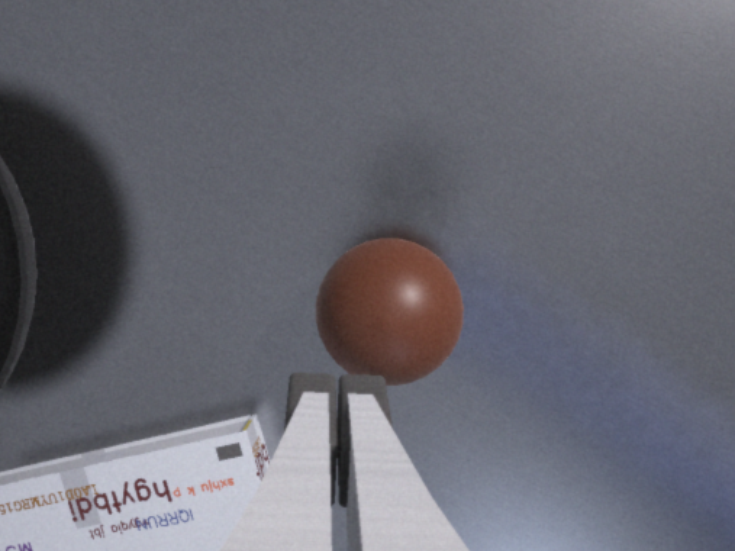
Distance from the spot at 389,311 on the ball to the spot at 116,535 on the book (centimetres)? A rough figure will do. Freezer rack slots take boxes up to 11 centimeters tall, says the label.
~18 centimeters
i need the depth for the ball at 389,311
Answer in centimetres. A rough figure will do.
~26 centimeters
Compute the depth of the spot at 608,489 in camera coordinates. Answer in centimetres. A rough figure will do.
~33 centimeters
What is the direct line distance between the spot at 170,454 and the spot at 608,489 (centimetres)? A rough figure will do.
~20 centimeters
